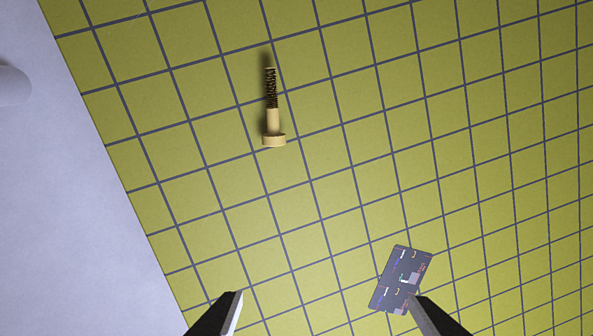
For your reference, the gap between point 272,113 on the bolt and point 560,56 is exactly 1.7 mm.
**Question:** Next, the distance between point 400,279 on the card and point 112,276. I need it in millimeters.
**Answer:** 867 mm

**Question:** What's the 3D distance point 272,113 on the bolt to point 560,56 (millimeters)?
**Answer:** 1.7 mm can't be right. It looks like about 325 mm.

